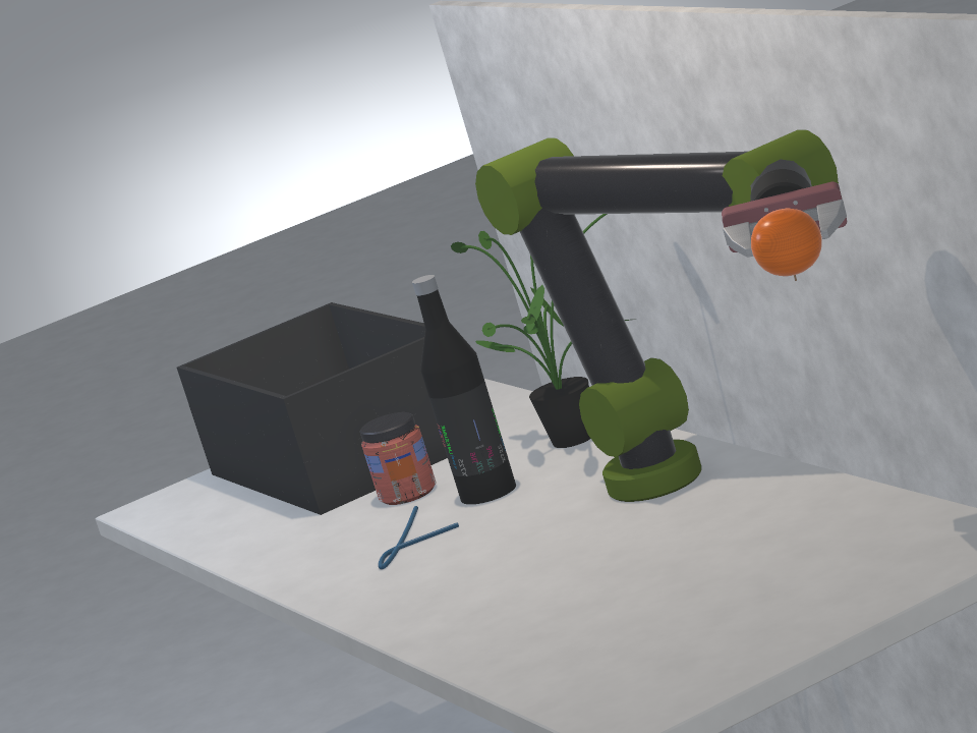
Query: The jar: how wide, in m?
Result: 0.08 m
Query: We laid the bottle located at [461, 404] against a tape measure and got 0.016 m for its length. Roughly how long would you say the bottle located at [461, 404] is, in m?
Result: It looks closer to 0.31 m, so I'd double-check that 0.016 m.
